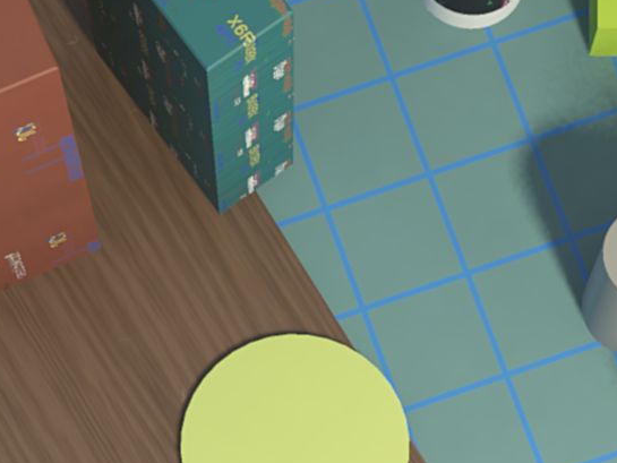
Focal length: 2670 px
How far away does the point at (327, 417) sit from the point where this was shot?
104.5 cm
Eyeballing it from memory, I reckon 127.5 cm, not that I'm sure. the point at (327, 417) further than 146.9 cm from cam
No
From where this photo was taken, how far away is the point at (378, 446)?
104.2 cm
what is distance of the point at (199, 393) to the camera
104.8 cm
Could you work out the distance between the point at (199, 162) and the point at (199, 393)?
9.1 cm
